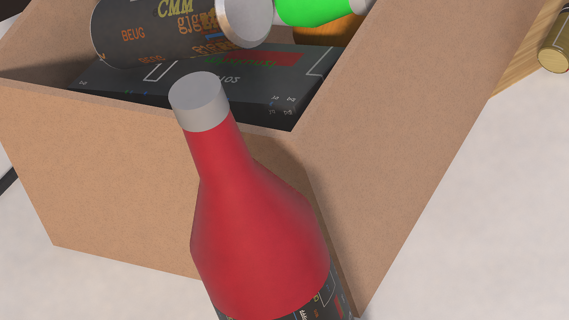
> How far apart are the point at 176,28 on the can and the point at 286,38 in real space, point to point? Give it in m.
About 0.253 m.
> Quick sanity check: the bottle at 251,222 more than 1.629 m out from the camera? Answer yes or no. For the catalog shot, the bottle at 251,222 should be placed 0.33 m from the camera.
no
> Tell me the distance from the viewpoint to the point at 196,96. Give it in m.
About 1.091 m from the camera.
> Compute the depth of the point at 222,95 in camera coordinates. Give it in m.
Around 1.093 m.
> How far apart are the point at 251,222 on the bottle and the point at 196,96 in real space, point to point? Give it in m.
Straight line: 0.087 m.
